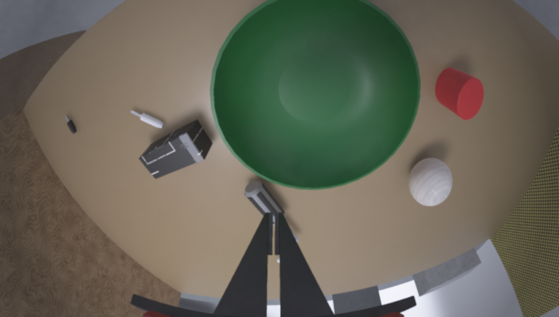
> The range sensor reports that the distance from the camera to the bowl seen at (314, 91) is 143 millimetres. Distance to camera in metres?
The camera depth at the bowl seen at (314, 91) is 0.143 m.
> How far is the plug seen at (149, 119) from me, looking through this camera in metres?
The plug seen at (149, 119) is at a depth of 0.15 m.
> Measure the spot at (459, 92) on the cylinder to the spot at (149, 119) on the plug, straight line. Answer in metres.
Taking depth into account, the spot at (459, 92) on the cylinder and the spot at (149, 119) on the plug are 0.263 m apart.
